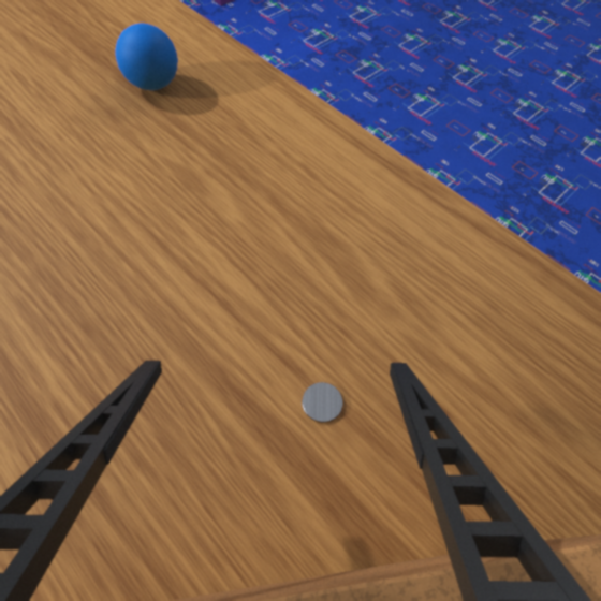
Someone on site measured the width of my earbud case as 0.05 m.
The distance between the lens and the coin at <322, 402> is 0.21 m.
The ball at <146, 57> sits 0.29 m from the camera.
